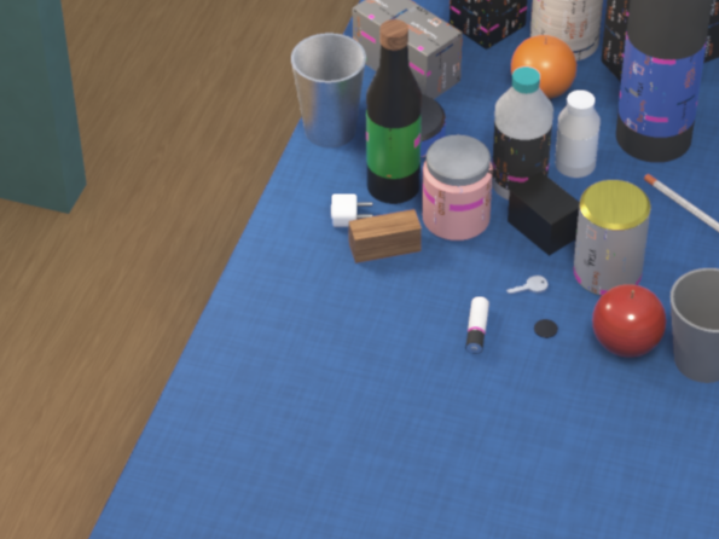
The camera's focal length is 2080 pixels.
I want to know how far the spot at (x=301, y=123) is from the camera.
Somewhere near 242 cm.
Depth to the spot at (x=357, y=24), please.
246 cm or so.
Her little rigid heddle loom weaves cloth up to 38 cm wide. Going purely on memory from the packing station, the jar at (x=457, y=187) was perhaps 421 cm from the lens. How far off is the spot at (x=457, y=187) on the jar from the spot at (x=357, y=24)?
Straight line: 32 cm.
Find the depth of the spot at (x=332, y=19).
Roughly 391 cm from the viewpoint.
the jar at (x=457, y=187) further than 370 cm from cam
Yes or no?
no
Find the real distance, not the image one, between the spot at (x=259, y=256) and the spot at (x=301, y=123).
Straight line: 22 cm.
